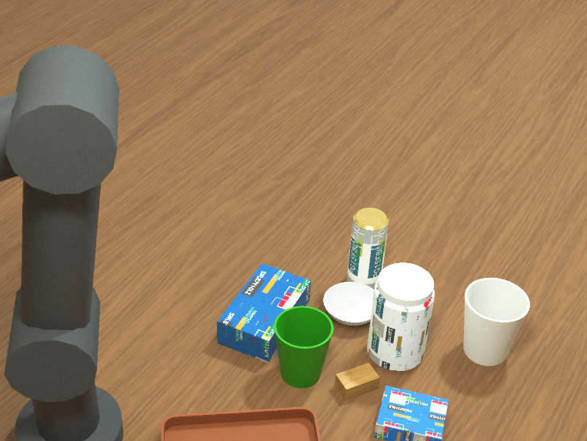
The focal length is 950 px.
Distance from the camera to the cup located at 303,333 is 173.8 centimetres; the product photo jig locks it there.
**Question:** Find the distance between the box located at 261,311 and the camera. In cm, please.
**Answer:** 178.1 centimetres

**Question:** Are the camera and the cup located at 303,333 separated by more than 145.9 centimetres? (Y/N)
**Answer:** Y

